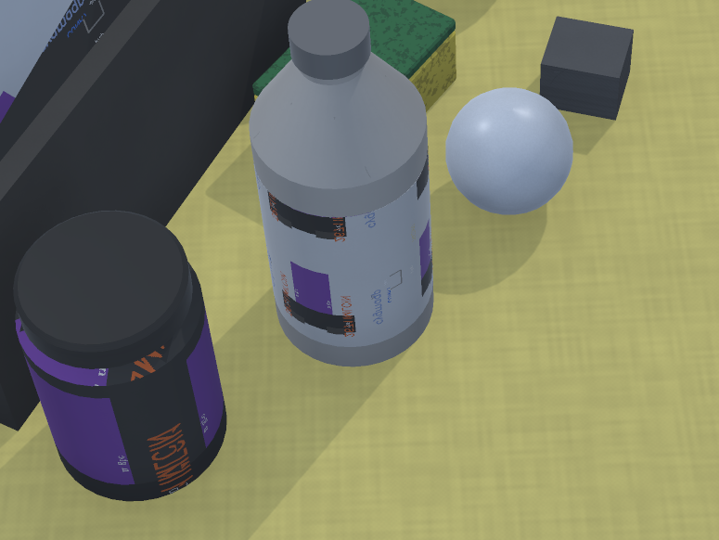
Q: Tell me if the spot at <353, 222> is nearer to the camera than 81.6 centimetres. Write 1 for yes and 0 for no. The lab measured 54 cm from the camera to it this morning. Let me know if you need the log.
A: 1.
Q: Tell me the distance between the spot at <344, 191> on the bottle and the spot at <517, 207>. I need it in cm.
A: It comes to 10.3 centimetres.
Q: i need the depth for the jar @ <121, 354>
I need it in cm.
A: The depth is 51.1 centimetres.
